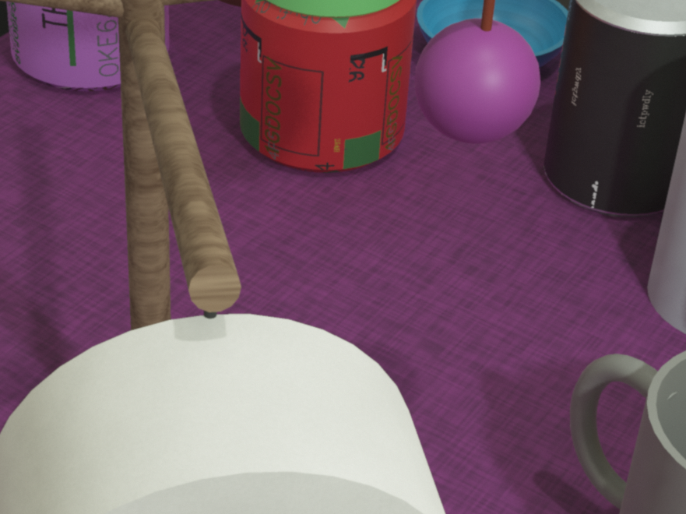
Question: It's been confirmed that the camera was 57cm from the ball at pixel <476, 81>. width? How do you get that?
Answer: Depth ≈ 57.0 cm, as given
Edge pixels: (432, 125), (521, 36)
Size in pixels = √((521 − 432)² + (125 − 36)²) = 126 px
Focal length ≈ 1550 px
Real size = depth × size in pixels ÷ focal length = 57.0 × 126 ÷ 1550 = 4.6 cm
